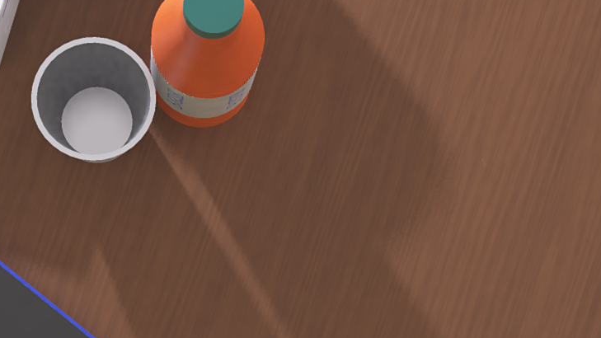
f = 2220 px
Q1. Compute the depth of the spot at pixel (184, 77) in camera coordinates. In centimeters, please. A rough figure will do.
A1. 117

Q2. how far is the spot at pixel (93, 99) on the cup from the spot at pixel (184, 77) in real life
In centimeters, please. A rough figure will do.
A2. 15

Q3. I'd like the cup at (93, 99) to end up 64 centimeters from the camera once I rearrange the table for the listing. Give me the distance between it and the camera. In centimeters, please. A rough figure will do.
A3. 130

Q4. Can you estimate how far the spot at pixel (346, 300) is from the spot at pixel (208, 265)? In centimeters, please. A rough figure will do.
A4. 8

